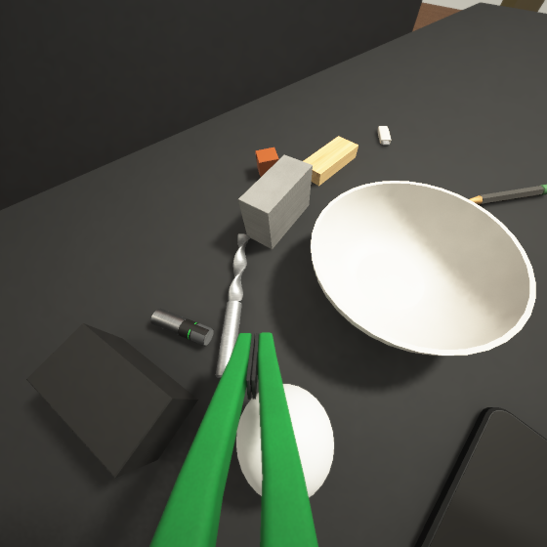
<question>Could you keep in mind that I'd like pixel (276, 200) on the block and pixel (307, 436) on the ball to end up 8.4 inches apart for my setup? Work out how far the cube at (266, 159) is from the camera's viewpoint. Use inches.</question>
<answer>~10.2 inches</answer>
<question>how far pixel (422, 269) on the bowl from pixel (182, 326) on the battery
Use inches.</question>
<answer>~8.2 inches</answer>
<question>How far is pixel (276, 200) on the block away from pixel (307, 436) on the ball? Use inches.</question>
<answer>~6.3 inches</answer>
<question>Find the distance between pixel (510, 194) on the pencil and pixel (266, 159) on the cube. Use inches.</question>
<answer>~10 inches</answer>
